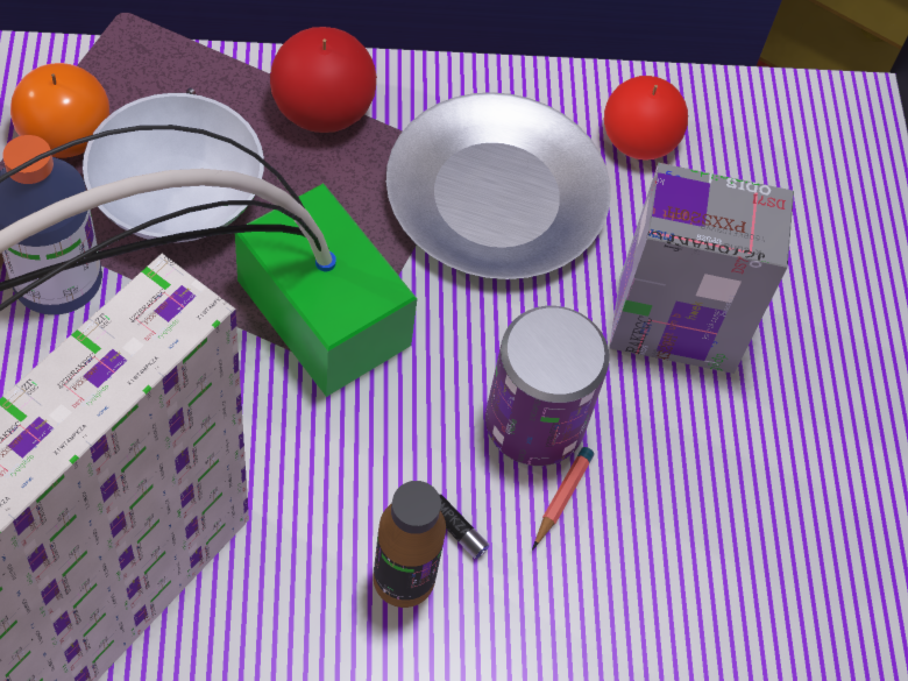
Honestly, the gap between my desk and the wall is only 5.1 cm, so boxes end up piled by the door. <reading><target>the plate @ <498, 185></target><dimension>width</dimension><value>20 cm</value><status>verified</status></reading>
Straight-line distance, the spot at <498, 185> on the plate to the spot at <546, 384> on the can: 29 cm.
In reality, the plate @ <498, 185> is 20 cm wide.
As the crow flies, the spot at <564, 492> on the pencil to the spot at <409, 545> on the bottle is 18.9 cm.
